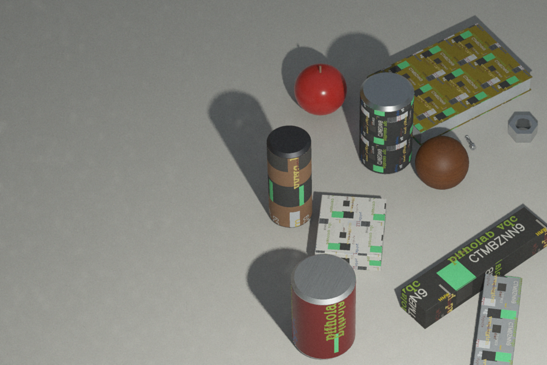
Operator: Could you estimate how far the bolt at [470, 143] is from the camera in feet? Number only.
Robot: 8.7
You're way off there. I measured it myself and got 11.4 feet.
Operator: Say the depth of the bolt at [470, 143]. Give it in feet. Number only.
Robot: 11.4
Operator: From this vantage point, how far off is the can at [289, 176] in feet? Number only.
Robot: 10.7
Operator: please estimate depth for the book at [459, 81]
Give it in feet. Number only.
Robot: 11.6
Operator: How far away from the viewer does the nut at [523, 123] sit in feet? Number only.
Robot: 11.5
